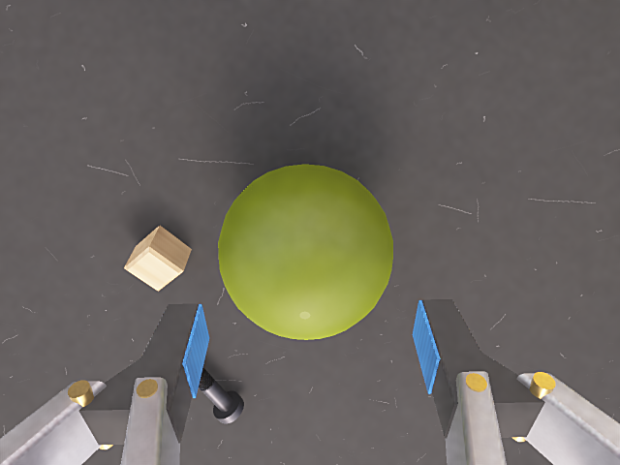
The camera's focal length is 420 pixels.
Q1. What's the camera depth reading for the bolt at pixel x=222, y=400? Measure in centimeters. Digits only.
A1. 26

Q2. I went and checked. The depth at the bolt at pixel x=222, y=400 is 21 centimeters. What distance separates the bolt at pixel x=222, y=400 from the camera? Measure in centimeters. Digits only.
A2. 21

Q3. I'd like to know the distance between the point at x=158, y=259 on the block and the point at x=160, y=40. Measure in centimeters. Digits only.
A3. 7.2

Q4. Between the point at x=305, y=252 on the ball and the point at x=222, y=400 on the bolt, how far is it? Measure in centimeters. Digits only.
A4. 13.7

